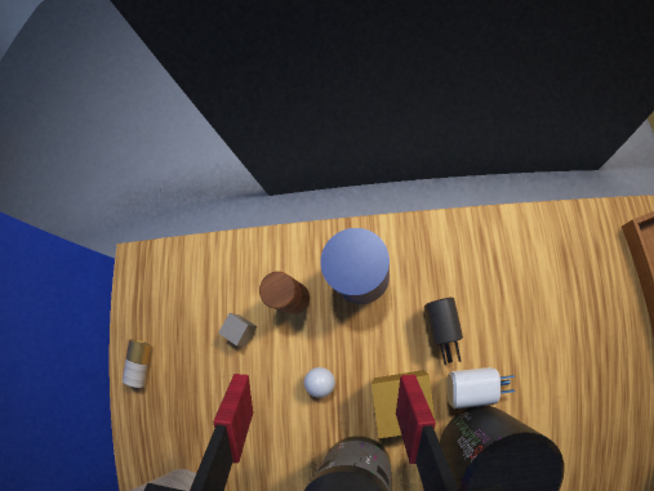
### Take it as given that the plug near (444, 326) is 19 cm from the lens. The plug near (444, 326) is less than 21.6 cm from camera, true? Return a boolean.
true

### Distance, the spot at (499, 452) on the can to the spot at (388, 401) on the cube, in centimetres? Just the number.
7.2

